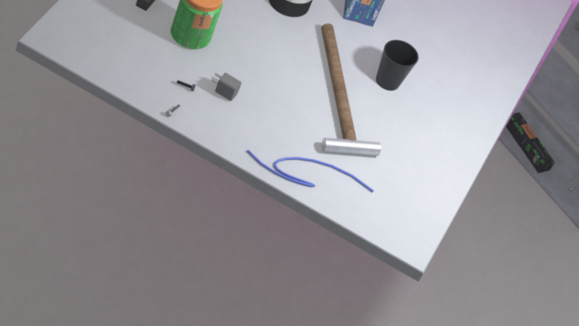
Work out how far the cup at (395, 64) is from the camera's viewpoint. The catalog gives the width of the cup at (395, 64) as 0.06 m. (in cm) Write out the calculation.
Physical span = 6.0 cm (given)
Opposite edges: (380, 61), (411, 70)
Span in pixels = √((411 − 380)² + (70 − 61)²) = 32 px
Focal length ≈ 1530 px
Distance from the camera = focal length × physical span / span in pixels = 1530 × 6.0 / 32 = 286.9 cm
